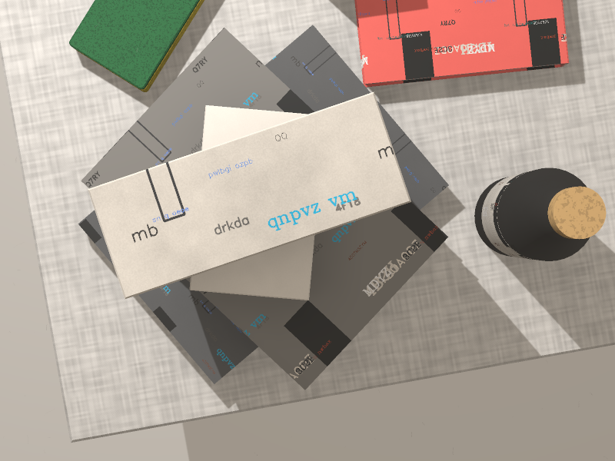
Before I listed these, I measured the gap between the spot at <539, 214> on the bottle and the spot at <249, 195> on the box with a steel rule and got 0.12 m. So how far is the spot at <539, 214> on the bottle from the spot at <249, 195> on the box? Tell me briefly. According to the information above, 0.12 m.
